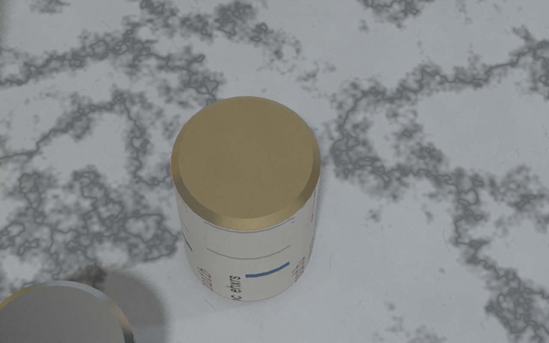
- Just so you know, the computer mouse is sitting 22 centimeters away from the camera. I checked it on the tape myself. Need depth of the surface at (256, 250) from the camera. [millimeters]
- 524 millimeters
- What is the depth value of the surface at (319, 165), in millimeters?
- 515 millimeters
